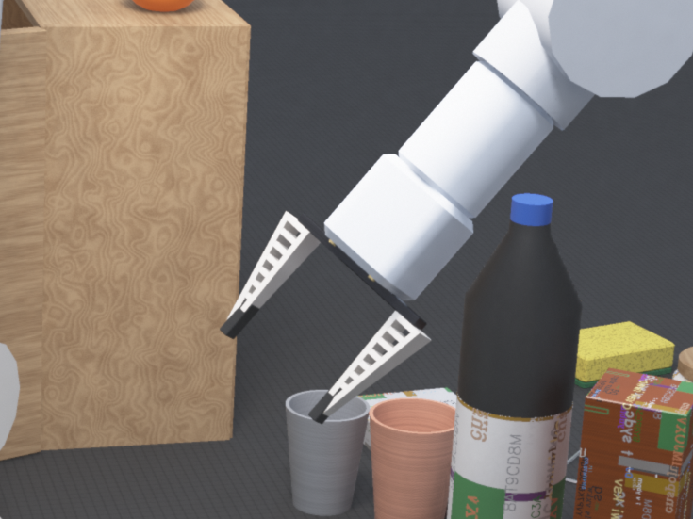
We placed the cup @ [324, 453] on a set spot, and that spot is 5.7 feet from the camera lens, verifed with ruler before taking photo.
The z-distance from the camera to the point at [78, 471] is 6 feet.
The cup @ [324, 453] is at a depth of 5.7 feet.
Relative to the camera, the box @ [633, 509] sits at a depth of 5.1 feet.
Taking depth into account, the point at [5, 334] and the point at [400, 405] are 1.1 feet apart.
